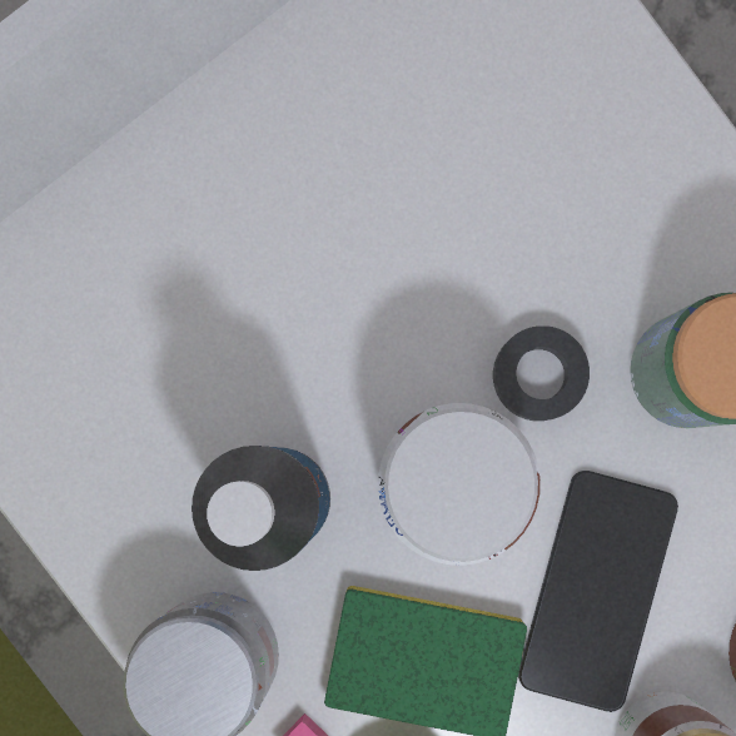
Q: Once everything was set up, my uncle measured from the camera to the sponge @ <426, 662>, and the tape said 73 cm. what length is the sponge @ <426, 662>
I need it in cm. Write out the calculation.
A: Distance from the camera = 73.0 cm, as given
Edge pixels: (336, 645), (515, 680)
Span in pixels = √((515 − 336)² + (680 − 645)²) = 182 px
Focal length ≈ 1190 px
Real span = distance from the camera × span in pixels ÷ focal length = 73.0 × 182 ÷ 1190 = 11.2 cm
